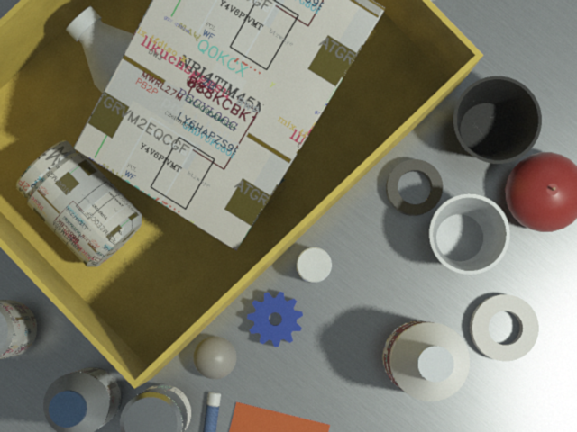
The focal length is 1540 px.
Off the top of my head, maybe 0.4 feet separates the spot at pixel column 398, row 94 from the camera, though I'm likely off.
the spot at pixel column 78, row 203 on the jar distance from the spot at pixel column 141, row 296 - 0.4 feet
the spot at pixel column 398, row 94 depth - 4.8 feet
